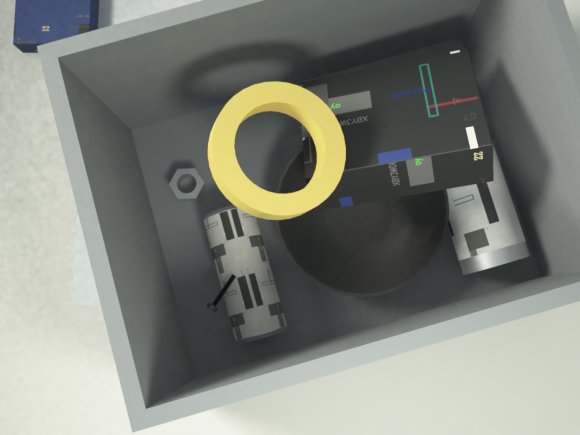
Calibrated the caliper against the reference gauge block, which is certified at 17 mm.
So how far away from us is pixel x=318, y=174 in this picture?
Somewhere near 563 mm.
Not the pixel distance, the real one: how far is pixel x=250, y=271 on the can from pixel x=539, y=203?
Close to 287 mm.
